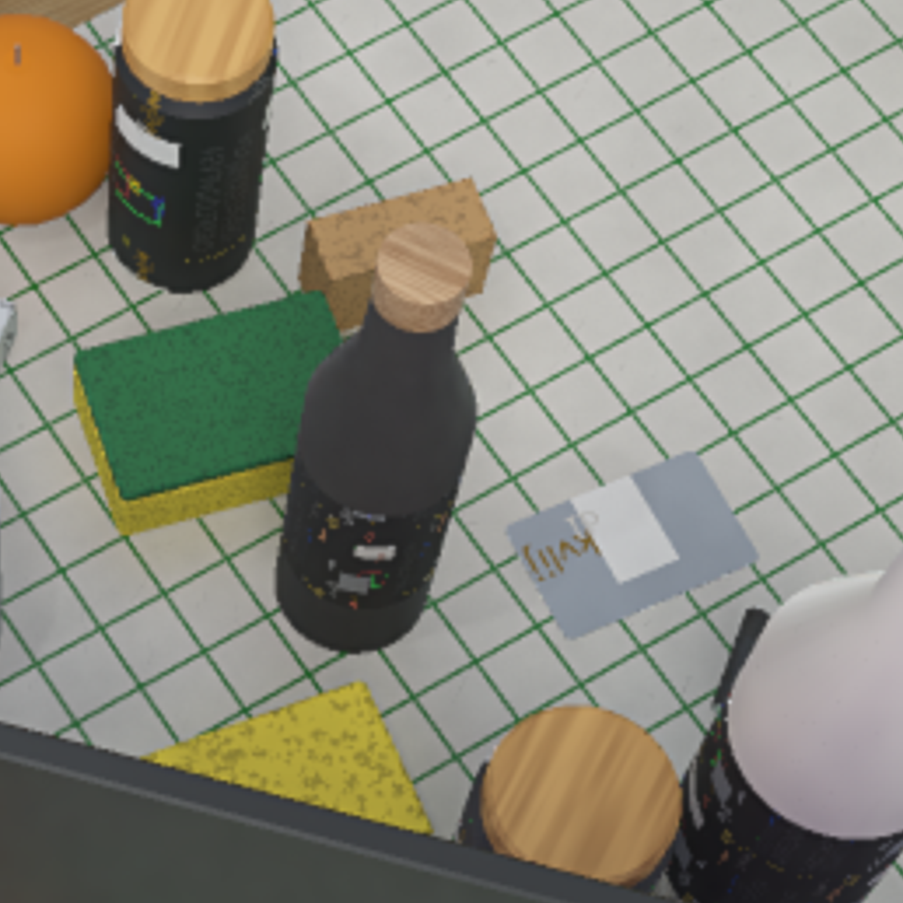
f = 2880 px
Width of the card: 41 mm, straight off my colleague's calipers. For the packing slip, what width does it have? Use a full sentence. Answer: The span of the card from edge to edge is 41 mm.
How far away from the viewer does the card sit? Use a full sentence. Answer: The card has a depth from the camera of 874 mm.
